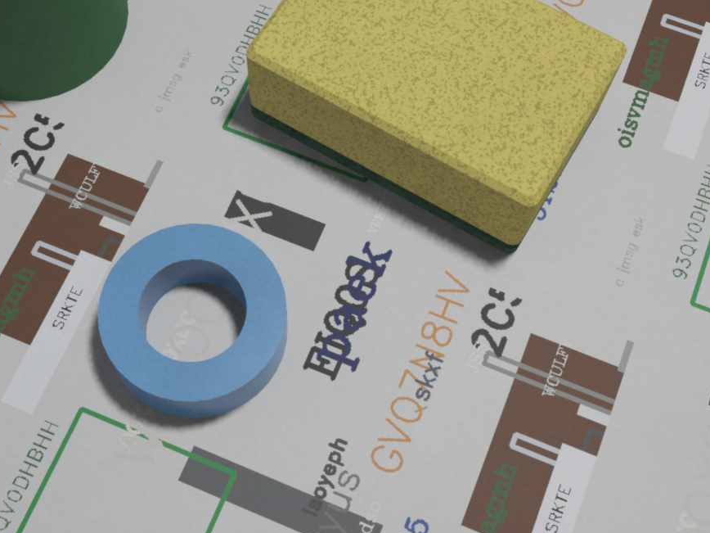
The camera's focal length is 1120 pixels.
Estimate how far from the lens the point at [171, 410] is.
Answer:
13 inches.
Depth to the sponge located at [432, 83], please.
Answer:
13.3 inches.
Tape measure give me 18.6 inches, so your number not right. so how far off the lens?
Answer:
18.6 inches.
